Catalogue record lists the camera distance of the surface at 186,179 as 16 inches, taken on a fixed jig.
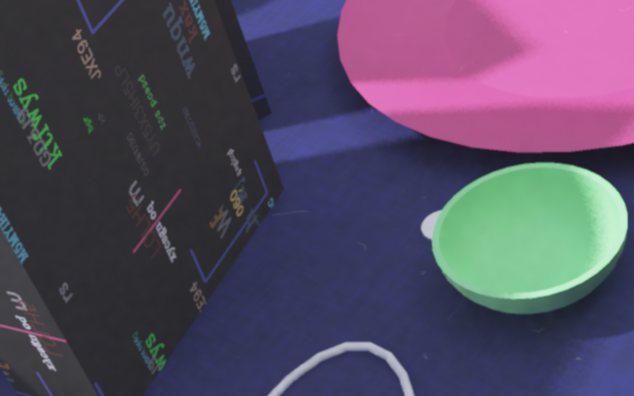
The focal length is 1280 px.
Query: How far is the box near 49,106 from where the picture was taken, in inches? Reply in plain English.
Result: That's 14 inches.
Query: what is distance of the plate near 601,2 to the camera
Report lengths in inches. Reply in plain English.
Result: The depth is 19 inches.
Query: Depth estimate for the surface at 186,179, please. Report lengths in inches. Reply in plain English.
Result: Using the given value, 16 inches.
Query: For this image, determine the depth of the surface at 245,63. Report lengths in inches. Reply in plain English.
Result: That's 19 inches.
